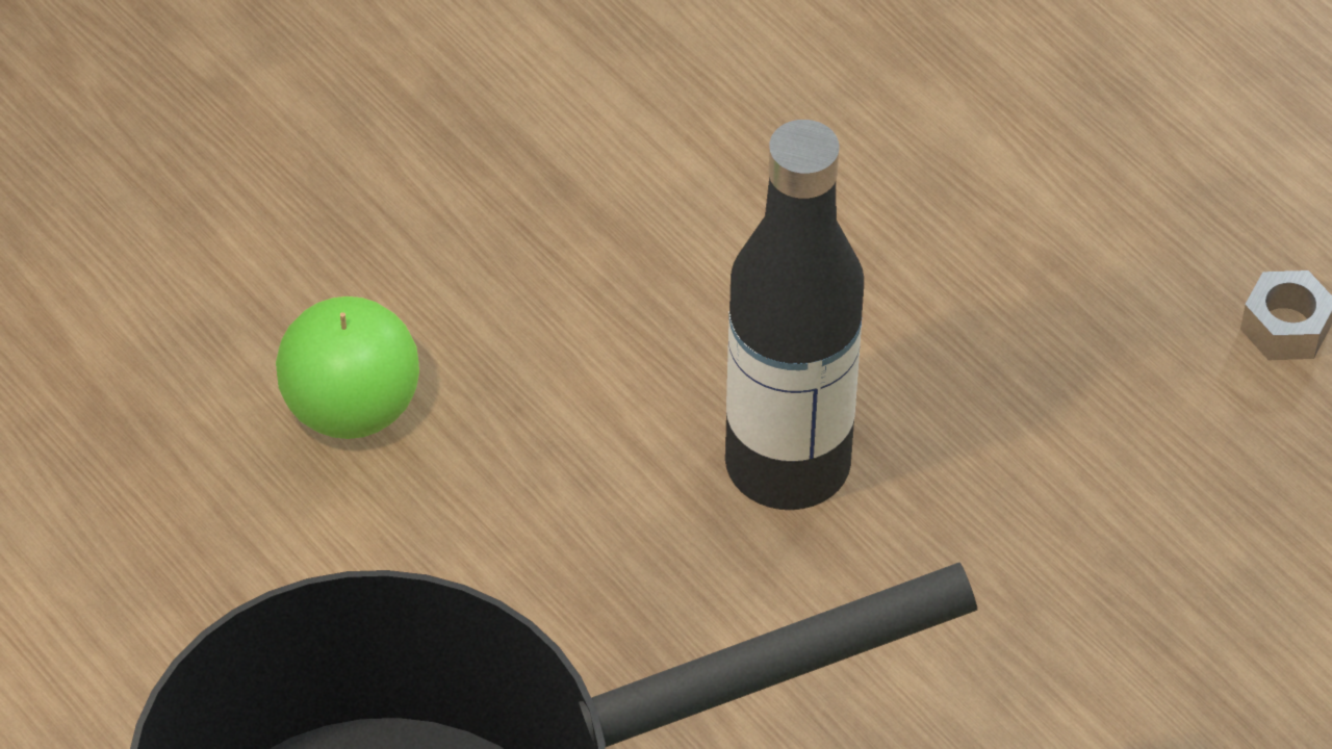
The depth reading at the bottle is 1.82m.
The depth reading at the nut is 1.97m.
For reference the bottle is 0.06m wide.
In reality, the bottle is 0.06m wide.
